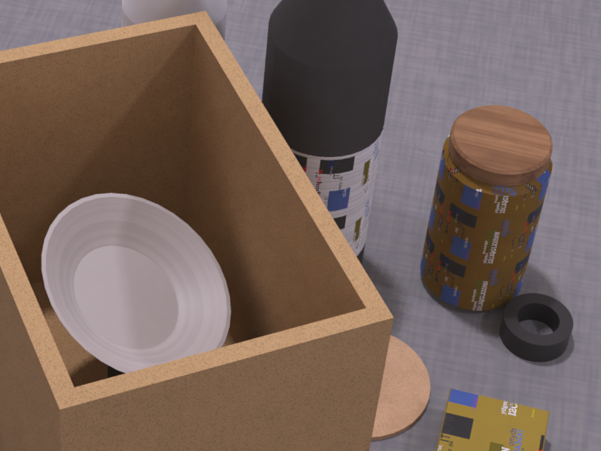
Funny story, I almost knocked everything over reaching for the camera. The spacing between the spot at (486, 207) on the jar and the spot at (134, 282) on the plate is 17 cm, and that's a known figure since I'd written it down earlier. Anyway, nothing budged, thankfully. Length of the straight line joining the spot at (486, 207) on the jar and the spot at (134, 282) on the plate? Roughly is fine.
It comes to 17 cm.

